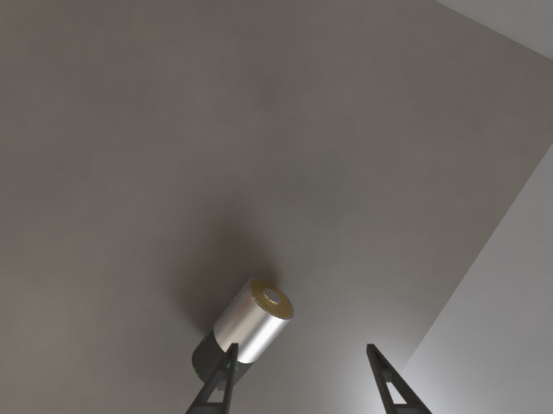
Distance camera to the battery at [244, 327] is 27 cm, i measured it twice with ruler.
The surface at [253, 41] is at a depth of 24 cm.
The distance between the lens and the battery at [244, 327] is 27 cm.
